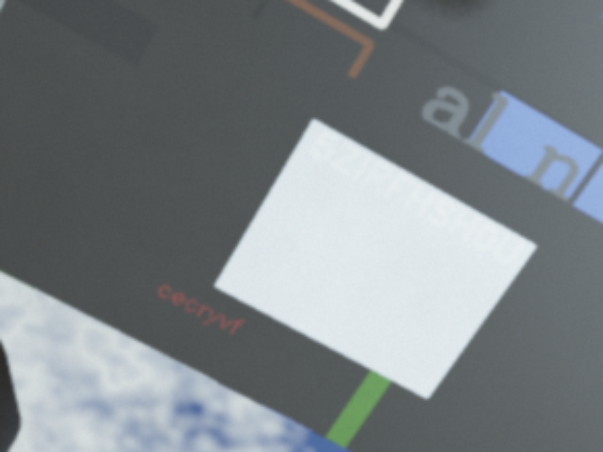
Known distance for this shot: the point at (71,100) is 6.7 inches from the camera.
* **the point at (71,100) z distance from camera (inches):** 6.7
